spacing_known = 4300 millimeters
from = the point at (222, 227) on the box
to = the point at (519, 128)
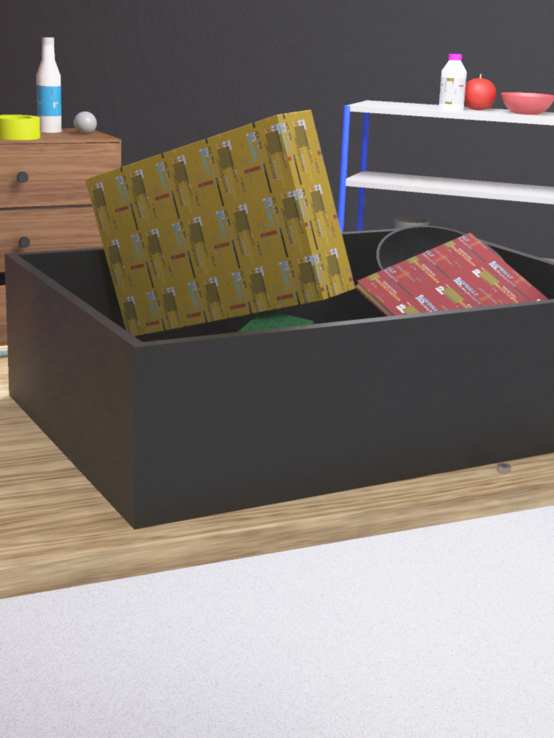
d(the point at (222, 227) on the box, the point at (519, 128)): 4300 millimeters.
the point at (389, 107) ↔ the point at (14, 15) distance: 3521 millimeters.
